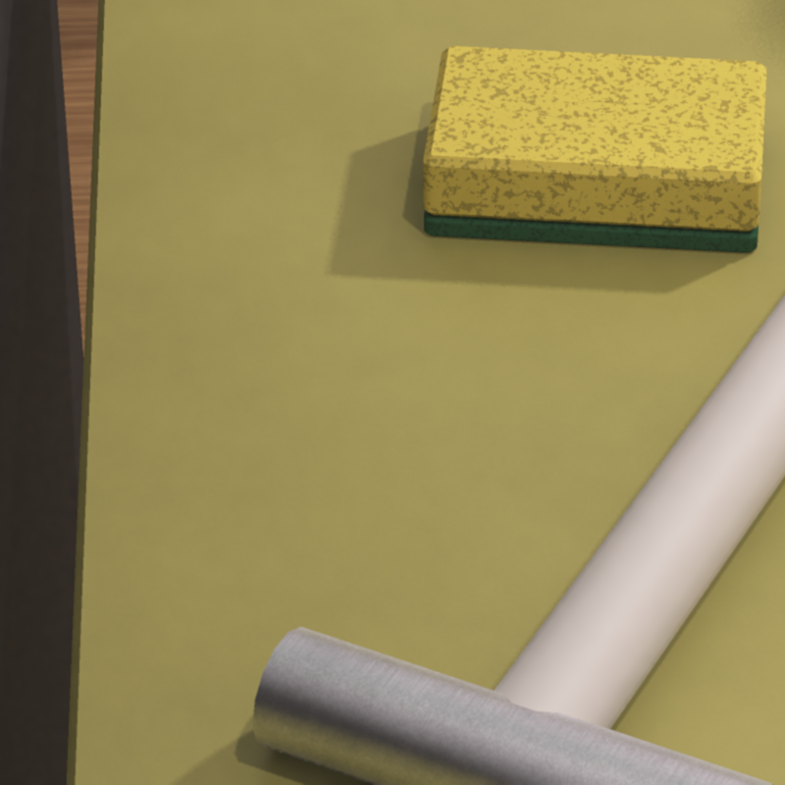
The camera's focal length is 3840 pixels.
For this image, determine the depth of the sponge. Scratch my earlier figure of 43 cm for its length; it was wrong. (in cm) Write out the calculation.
Real size ≈ 8.5 cm
Edges: (427, 140), (761, 157)
Size in pixels = √((761 - 427)² + (157 - 140)²) = 334 px
Distance = focal length × real size / size in pixels = 3840 × 8.5 / 334 = 97.7 cm
